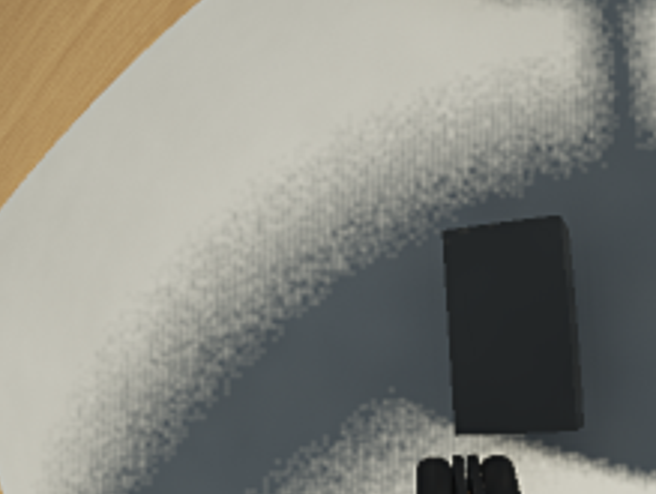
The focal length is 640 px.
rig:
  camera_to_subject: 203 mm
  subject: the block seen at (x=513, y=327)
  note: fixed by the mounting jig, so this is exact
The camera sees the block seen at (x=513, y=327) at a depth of 203 mm.
